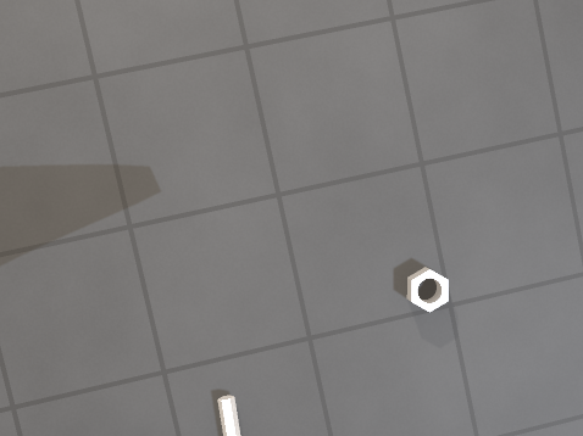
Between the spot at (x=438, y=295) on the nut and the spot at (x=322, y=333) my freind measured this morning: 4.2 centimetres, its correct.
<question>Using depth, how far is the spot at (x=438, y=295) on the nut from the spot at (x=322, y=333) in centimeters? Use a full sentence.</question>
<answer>Between the spot at (x=438, y=295) on the nut and the spot at (x=322, y=333), the distance is 4.2 centimetres.</answer>
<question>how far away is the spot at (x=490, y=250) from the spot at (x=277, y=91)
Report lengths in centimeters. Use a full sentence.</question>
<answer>Measured point to point, the spot at (x=277, y=91) and the spot at (x=490, y=250) are 9.3 centimetres apart.</answer>
